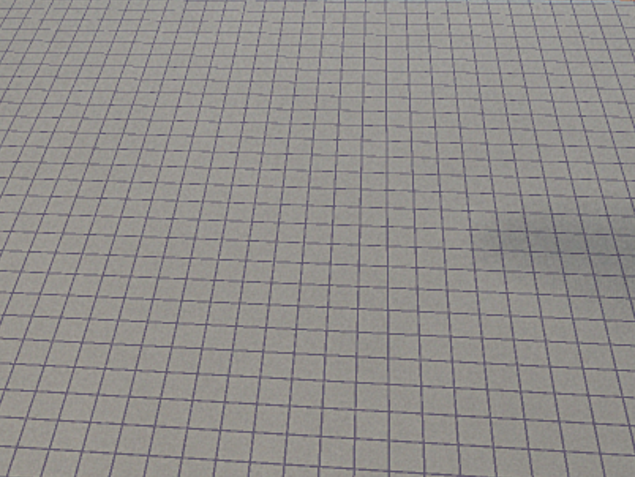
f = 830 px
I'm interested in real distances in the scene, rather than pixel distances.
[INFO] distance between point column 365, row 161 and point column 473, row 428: 10.7 cm
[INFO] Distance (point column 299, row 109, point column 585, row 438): 15.4 cm
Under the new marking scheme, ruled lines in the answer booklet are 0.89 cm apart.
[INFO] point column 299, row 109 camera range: 30.4 cm
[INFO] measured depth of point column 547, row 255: 25.2 cm
